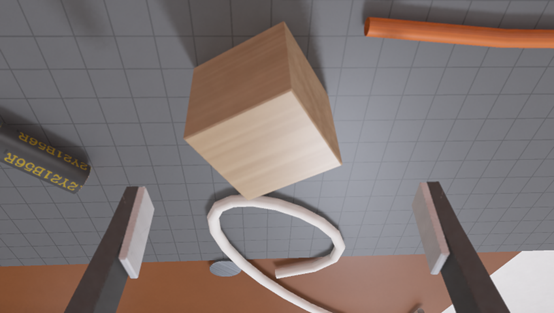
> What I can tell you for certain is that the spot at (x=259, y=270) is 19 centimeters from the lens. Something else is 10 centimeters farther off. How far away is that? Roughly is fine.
It works out to 29 centimeters.
